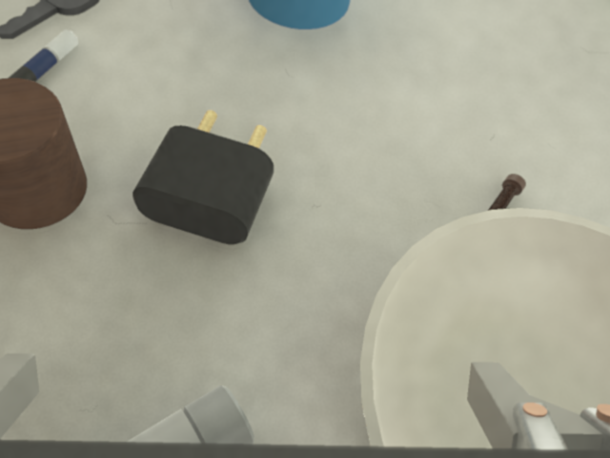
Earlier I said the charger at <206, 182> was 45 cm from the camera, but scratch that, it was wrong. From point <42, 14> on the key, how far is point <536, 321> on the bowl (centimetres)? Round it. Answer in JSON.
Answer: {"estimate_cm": 22}
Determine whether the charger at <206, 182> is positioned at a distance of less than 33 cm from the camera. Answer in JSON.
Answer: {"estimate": true}
